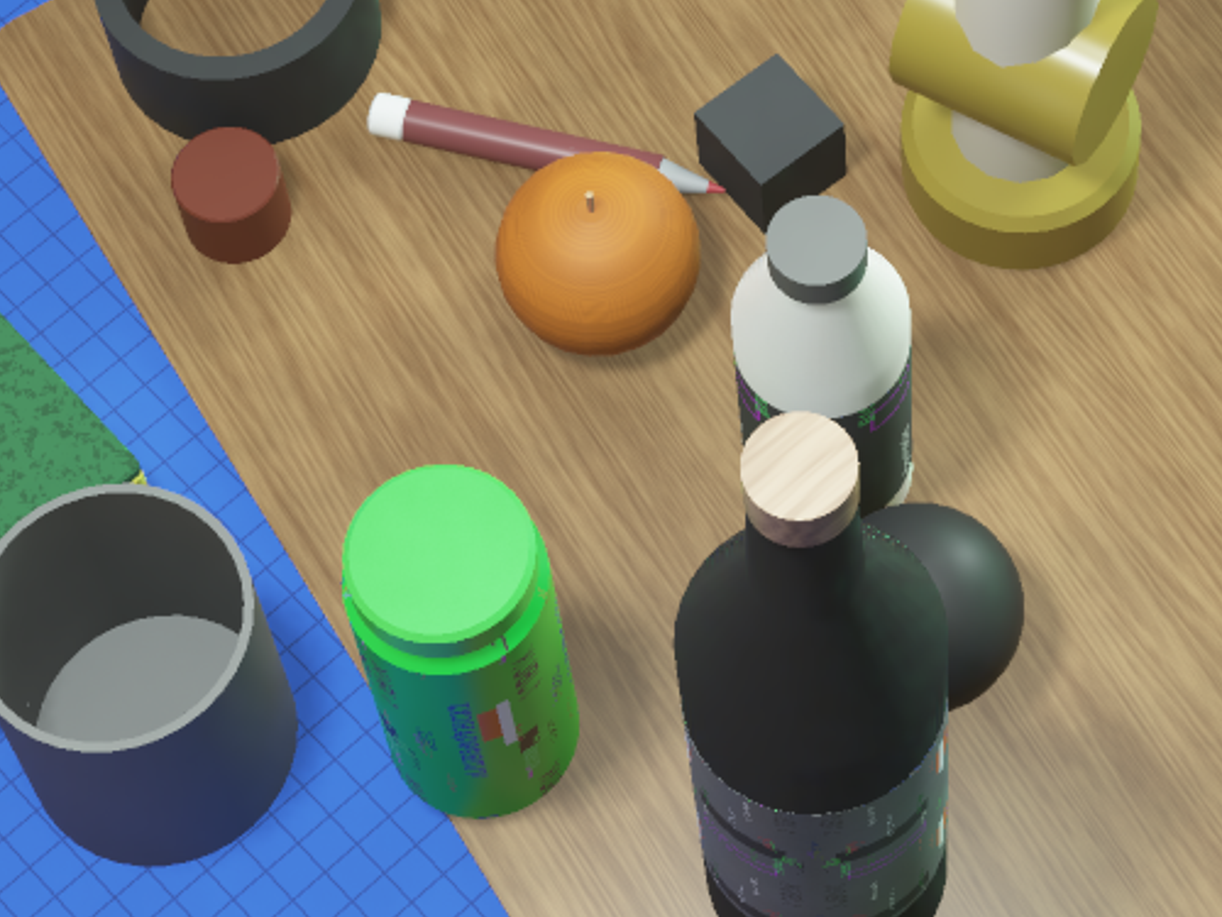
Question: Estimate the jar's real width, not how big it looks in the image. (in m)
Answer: For the jar, the width is 0.06 metres.

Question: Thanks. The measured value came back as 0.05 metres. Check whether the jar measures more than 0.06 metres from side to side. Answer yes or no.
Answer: no

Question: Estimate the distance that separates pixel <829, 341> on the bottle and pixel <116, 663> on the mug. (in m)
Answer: The distance from pixel <829, 341> on the bottle to pixel <116, 663> on the mug is 0.23 metres.

